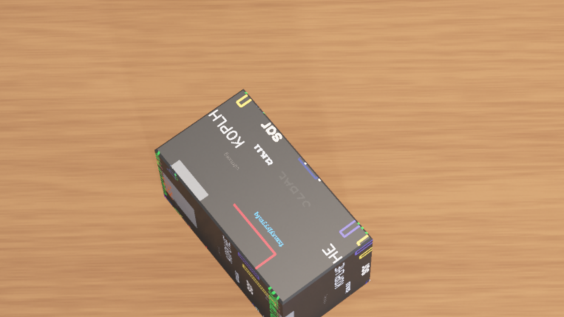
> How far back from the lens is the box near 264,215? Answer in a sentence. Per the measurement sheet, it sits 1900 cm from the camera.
I think there's been a mix-up: it looks like 60.3 cm, not 1900 cm.
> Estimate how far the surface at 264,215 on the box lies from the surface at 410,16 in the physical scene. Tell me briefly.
It comes to 12.7 cm.
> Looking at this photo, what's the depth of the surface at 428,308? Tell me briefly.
The surface at 428,308 sits about 63.3 cm away.
